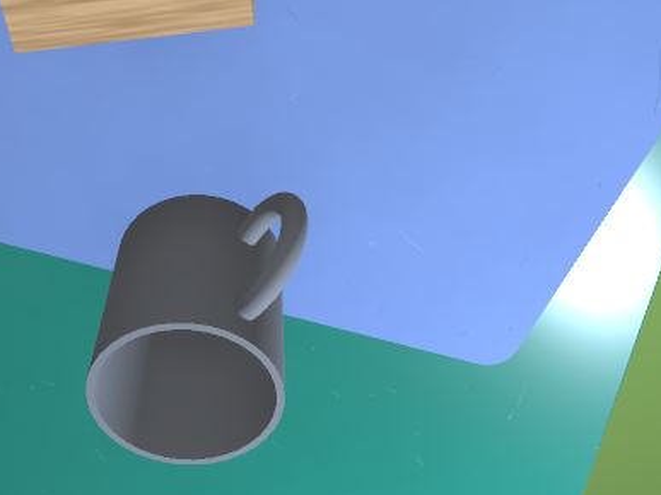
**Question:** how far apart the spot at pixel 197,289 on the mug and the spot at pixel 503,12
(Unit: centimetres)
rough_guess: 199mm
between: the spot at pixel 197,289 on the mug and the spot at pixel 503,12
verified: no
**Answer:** 15.5 cm

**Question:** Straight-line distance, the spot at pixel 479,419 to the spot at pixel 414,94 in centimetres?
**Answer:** 19.4 cm

